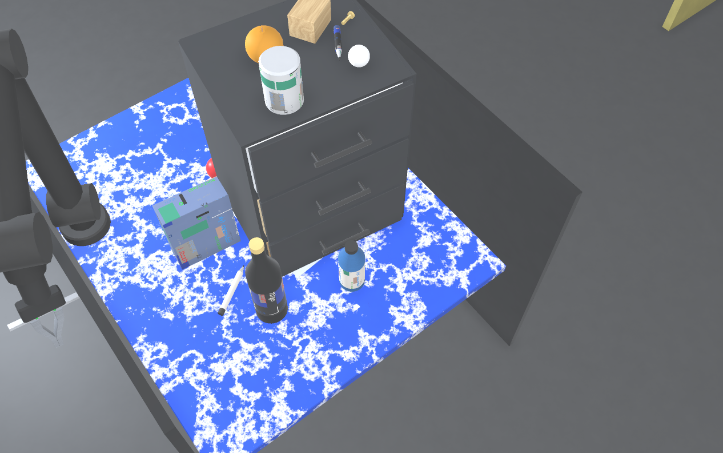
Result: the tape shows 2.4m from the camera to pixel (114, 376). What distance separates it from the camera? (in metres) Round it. 2.4m.
